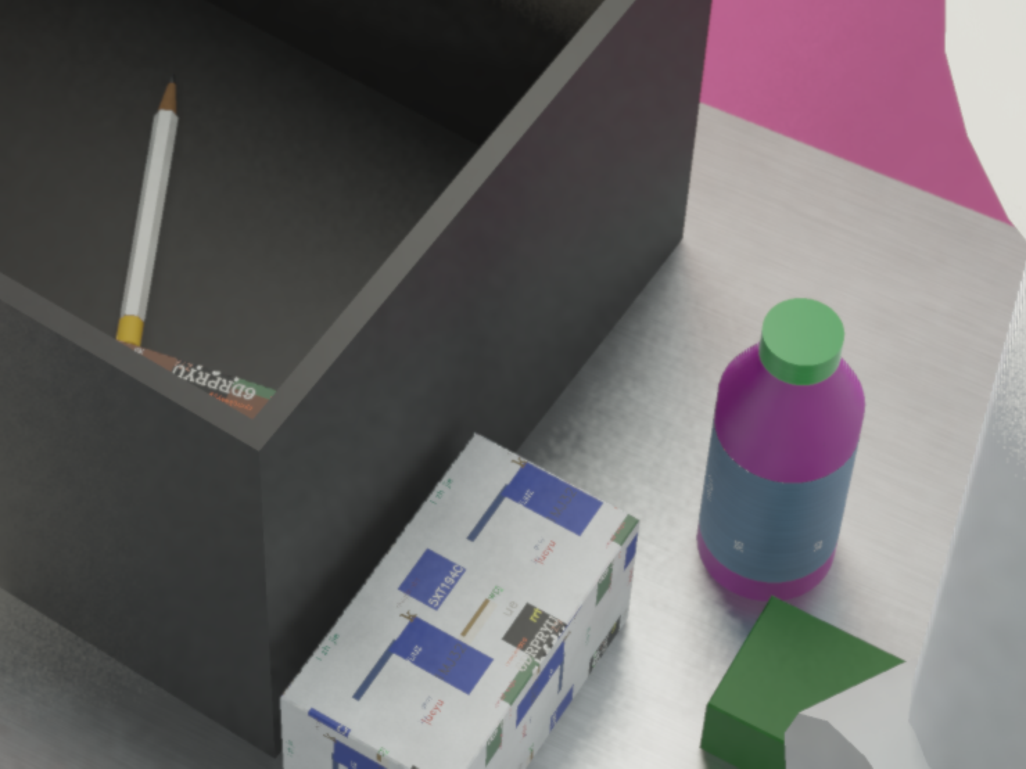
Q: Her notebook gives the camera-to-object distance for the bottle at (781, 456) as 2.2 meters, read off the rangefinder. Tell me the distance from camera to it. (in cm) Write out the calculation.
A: Distance = 220.0 cm, as given
Answer: 220.0 cm
